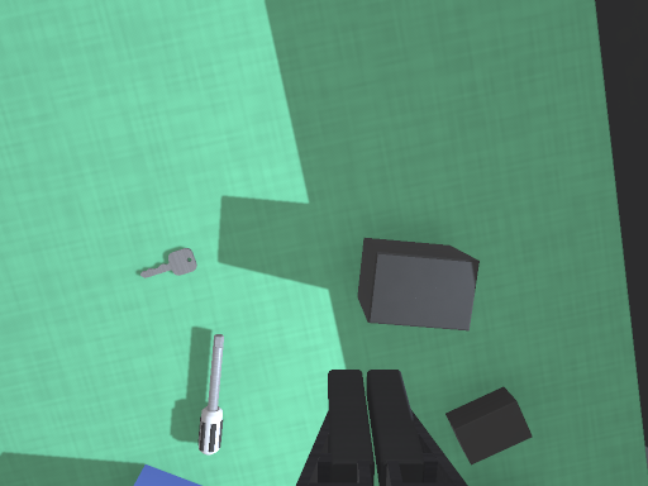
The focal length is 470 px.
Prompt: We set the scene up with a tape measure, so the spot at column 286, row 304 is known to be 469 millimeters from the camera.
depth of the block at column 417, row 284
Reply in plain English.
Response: The distance from the camera to the block at column 417, row 284 is 384 millimeters.

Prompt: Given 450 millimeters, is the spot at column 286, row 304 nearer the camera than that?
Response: no

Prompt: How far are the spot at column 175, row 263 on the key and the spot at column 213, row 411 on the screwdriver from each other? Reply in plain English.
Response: From the spot at column 175, row 263 on the key to the spot at column 213, row 411 on the screwdriver it is 152 millimeters.

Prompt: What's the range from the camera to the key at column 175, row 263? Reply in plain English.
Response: The key at column 175, row 263 is at a depth of 454 millimeters.

